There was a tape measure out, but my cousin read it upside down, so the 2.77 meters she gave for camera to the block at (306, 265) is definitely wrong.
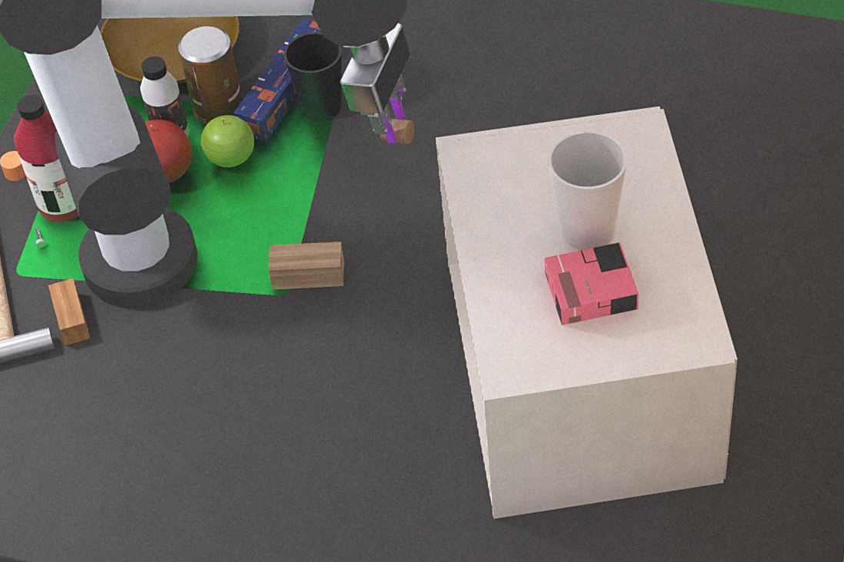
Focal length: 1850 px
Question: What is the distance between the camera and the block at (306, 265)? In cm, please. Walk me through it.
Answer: Actual span ≈ 5.2 cm
Edge pixels: (305, 244), (307, 287)
Span in the image = √((307 − 305)² + (287 − 244)²) = 43 px
Distance = focal length × actual span ÷ span in the image = 1850 × 5.2 ÷ 43 = 223.7 cm
